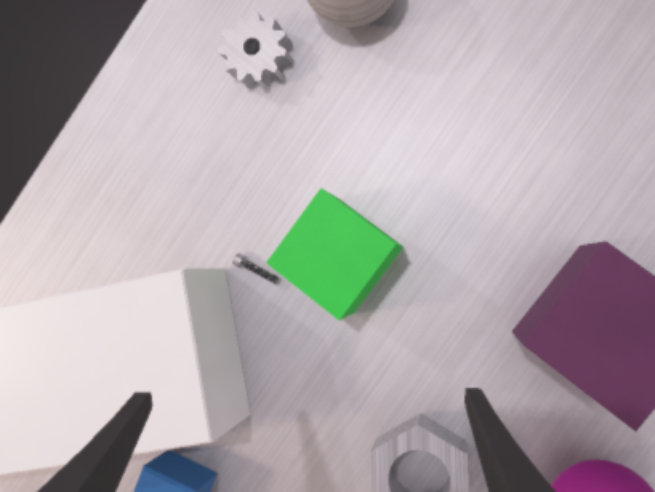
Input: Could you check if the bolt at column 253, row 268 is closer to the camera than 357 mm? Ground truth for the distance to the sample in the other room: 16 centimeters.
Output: yes
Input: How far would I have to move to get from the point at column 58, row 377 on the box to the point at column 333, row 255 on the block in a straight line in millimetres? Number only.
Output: 121
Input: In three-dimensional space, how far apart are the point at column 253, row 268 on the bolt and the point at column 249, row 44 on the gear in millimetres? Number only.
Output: 102
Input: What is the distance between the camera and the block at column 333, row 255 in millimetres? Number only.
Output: 238
